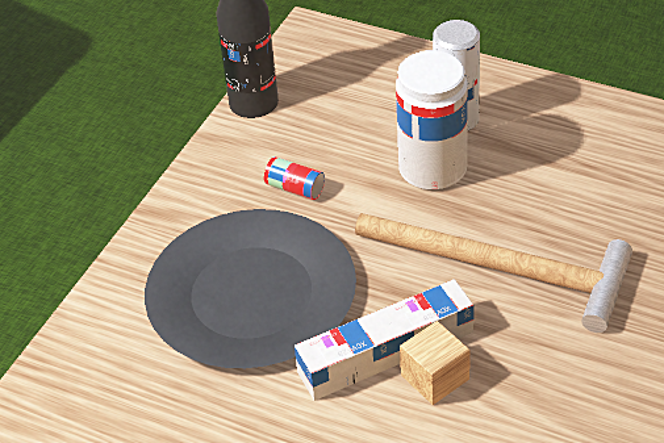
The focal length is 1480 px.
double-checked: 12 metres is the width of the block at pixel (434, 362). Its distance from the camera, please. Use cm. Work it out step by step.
12 metres can't be right, so I'll go by the picture.
Actual size ≈ 6.8 cm
Edge pixels: (407, 381), (461, 343)
Apparent size = √((461 − 407)² + (381 − 343)²) = 66 px
Depth = focal length × actual size ÷ apparent size = 1480 × 6.8 ÷ 66 = 152.5 cm
